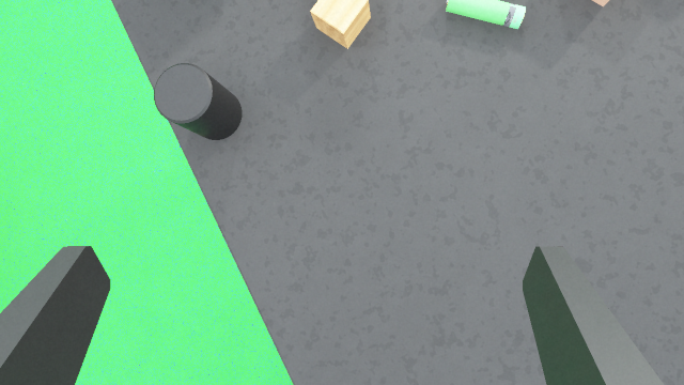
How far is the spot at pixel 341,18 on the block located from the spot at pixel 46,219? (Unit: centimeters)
118.8 cm.
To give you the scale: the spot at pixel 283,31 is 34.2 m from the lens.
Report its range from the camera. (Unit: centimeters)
That 34.2 m doesn't fit this picture. I'd estimate 34.2 cm.
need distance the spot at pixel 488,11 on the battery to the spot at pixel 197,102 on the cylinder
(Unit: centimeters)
19.7 cm.
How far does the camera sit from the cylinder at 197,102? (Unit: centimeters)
28.4 cm.
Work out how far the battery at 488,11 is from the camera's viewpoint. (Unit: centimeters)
31.2 cm.
